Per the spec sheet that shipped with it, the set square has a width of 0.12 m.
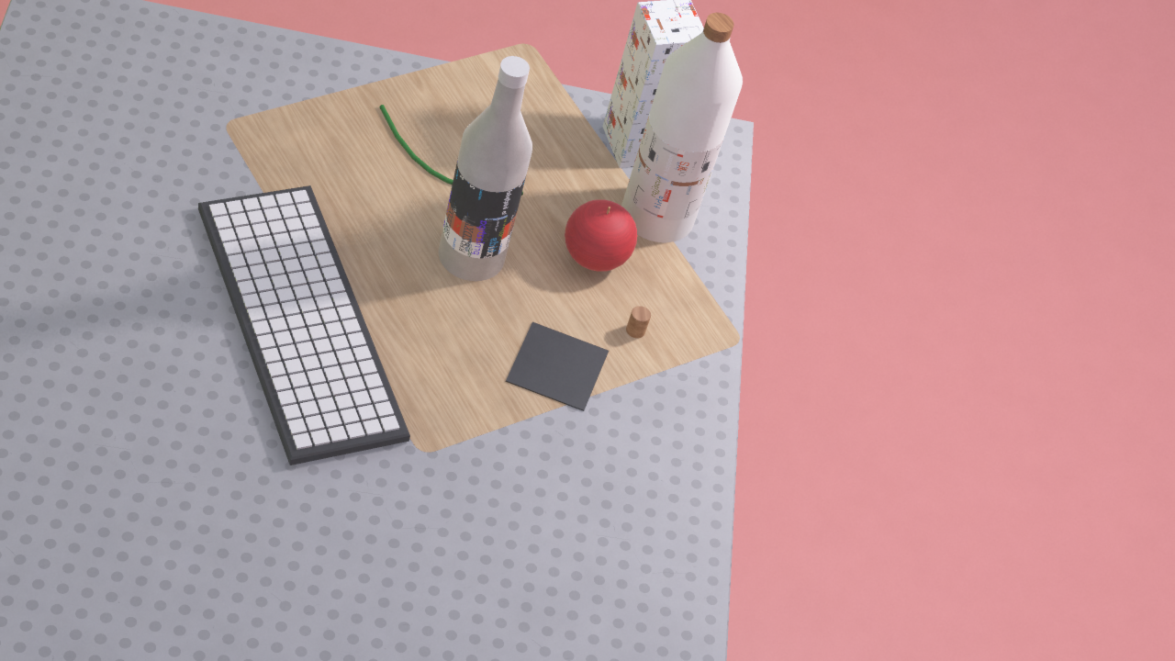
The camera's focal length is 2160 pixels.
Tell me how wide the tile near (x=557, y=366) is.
Width-wise, the tile near (x=557, y=366) comes in at 0.09 m.
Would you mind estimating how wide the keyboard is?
Width-wise, the keyboard comes in at 0.13 m.
